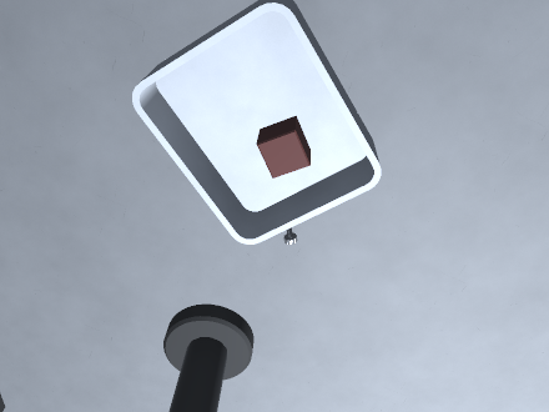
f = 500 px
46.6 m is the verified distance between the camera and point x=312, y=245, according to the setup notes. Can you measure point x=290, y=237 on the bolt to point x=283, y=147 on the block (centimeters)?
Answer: 10.3cm.
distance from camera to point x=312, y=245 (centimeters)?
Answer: Roughly 46.6cm. The 46.6 m figure must have the wrong number or unit.
